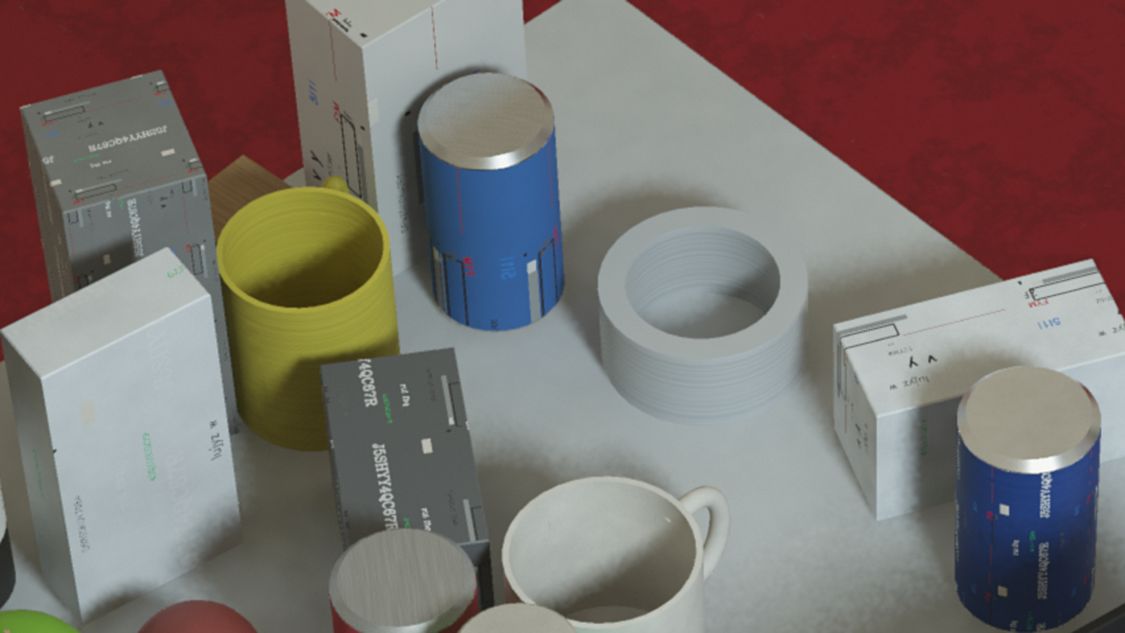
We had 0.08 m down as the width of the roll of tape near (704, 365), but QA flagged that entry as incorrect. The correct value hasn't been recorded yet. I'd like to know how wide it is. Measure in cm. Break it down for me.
Distance ≈ 267.9 cm
Edge pixels: (600, 315), (807, 315)
Size in pixels = 807 − 600 = 207 px
Focal length ≈ 5540 px
Real size = distance × size in pixels / focal length = 267.9 × 207 / 5540 = 10.0 cm
